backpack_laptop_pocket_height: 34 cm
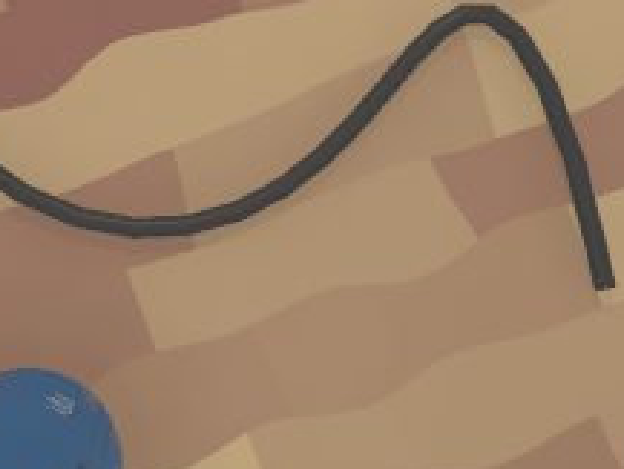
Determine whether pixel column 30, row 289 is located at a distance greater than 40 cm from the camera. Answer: No
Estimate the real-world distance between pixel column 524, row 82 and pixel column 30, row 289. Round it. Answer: About 15 cm
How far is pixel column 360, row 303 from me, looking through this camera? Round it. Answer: About 36 cm
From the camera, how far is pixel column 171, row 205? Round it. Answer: About 35 cm
